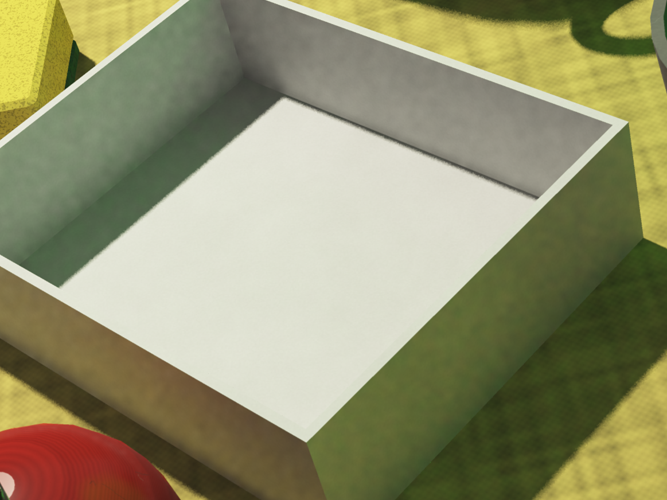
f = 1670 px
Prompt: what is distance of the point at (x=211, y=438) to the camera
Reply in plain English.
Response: The distance between the lens and the point at (x=211, y=438) is 449 mm.

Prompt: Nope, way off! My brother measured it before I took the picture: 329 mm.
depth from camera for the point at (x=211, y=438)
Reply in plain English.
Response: Measured from the camera, the point at (x=211, y=438) is 329 mm away.

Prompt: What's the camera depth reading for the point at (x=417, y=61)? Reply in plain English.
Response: The range from the camera to the point at (x=417, y=61) is 374 mm.

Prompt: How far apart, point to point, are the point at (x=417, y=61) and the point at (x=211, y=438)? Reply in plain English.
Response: A string stretched from the point at (x=417, y=61) to the point at (x=211, y=438) would measure 101 mm.

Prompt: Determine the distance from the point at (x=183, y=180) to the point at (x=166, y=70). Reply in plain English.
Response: The distance from the point at (x=183, y=180) to the point at (x=166, y=70) is 28 mm.

